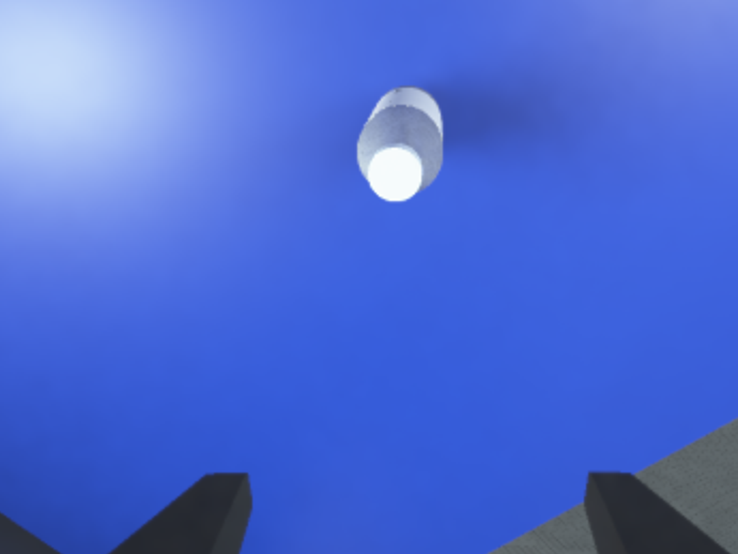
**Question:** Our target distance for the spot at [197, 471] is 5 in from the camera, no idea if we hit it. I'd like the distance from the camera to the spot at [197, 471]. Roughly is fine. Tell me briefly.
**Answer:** Close to 27 in.

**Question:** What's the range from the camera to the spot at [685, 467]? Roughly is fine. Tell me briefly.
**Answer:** Estimated at 60 in.

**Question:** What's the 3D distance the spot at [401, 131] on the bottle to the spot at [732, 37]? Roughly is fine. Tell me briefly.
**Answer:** About 11 in.

